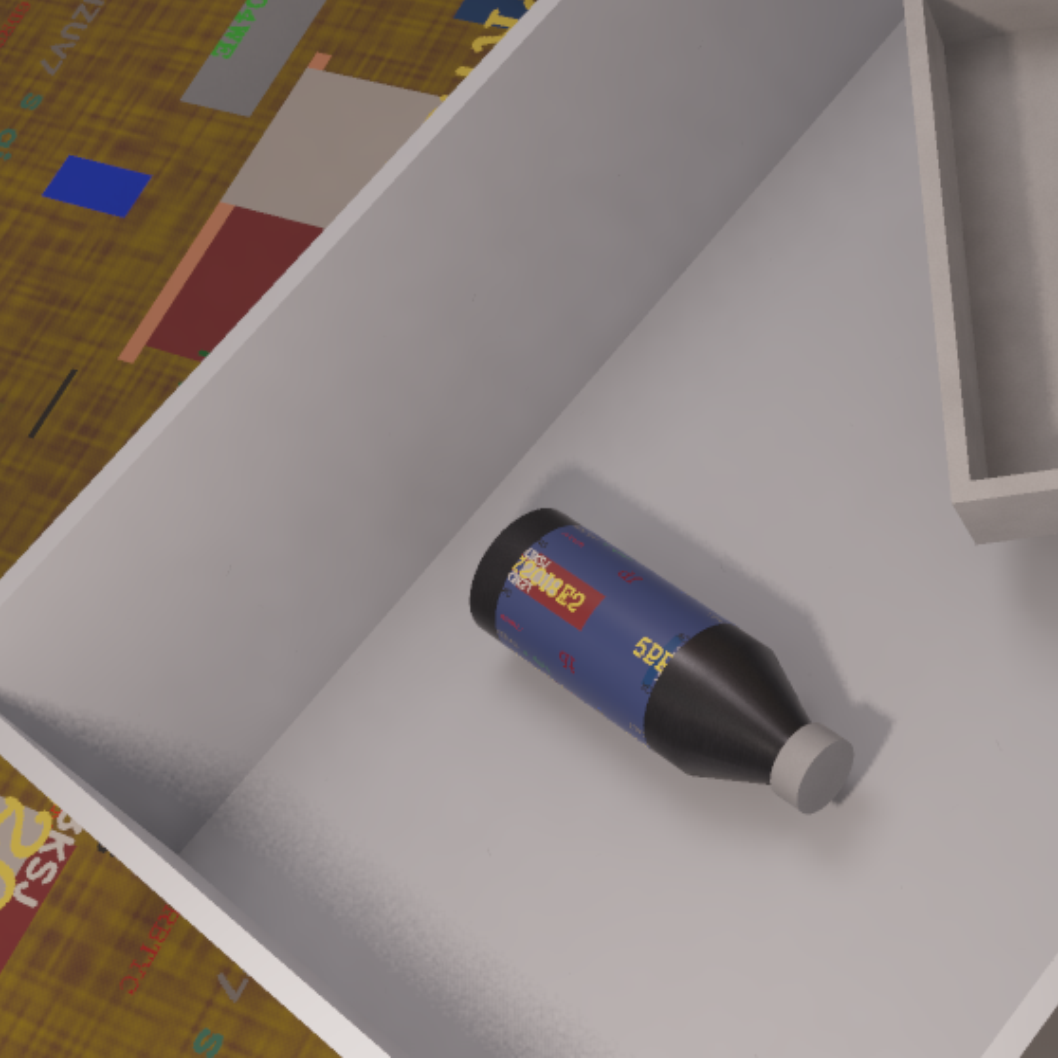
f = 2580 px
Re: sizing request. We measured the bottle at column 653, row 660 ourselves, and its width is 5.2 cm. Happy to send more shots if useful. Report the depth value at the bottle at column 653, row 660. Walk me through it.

Real span = 5.2 cm (your figure)
Edges: (623, 729), (704, 608)
Span in the image = √((704 − 623)² + (729 − 608)²) = 146 px
Distance from the camera = focal length × real span / span in the image = 2580 × 5.2 / 146 = 91.9 cm
